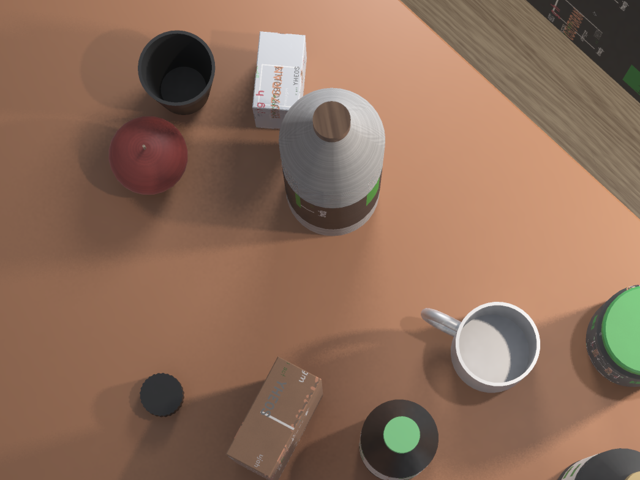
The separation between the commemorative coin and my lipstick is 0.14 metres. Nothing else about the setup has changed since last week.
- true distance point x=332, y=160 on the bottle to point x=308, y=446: 0.35 metres
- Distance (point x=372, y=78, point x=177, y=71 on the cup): 0.18 metres
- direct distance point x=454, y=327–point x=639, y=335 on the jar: 0.16 metres
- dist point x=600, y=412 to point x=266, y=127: 0.41 metres
